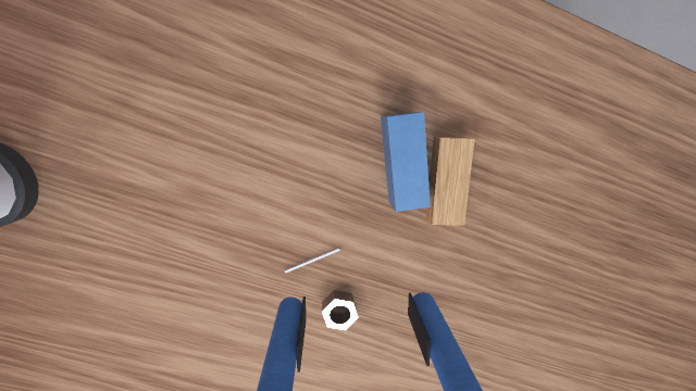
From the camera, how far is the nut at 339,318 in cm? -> 40.6
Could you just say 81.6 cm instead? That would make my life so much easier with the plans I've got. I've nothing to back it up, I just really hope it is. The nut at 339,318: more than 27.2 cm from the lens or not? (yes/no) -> yes
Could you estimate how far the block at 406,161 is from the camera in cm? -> 33.5
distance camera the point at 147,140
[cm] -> 35.1
